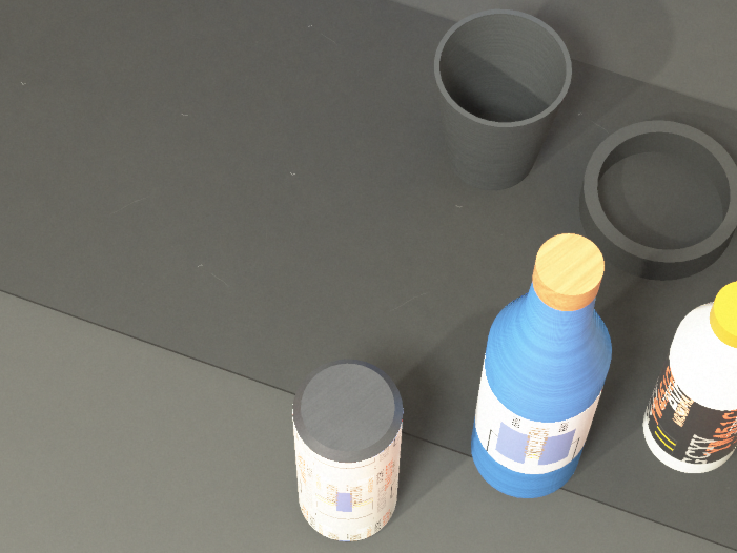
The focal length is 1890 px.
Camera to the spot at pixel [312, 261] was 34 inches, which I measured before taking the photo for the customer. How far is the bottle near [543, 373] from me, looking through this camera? 27.7 inches
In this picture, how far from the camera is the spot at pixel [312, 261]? 34 inches
